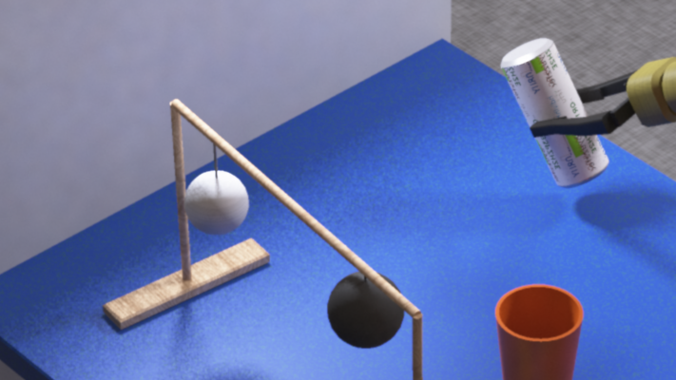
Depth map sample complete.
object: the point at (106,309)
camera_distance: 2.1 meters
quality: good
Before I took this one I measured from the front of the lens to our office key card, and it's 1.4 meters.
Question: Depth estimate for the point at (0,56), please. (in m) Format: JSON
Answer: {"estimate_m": 2.04}

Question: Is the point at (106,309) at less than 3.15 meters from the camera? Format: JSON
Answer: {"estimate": true}

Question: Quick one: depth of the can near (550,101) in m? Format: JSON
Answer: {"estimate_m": 2.14}

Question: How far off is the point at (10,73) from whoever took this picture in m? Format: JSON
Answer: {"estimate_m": 2.06}

